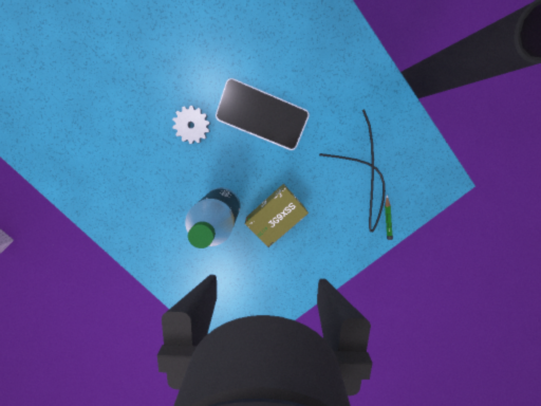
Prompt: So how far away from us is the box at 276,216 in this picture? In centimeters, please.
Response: 40.9 cm.

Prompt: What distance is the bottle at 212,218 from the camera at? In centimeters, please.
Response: 31.5 cm.

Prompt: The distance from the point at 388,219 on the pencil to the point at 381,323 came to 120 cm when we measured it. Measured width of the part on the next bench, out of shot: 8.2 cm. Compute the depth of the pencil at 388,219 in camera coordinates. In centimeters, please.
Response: 48.2 cm.

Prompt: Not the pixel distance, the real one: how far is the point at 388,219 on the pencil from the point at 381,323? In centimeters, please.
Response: 120 cm.

